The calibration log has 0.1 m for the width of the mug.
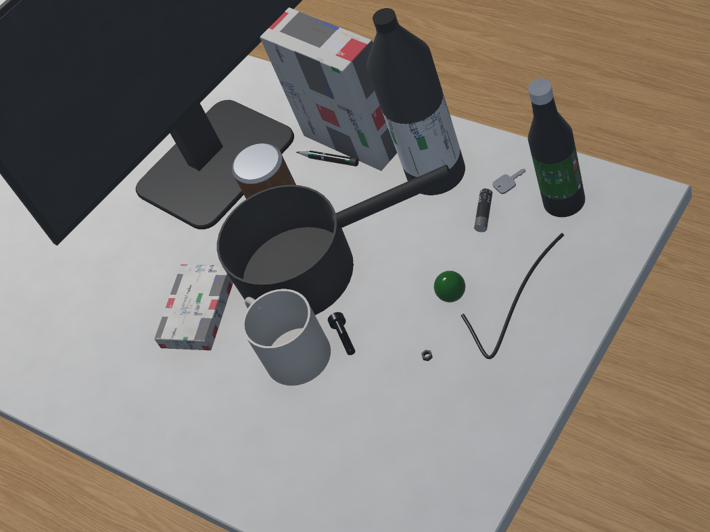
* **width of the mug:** 0.1 m
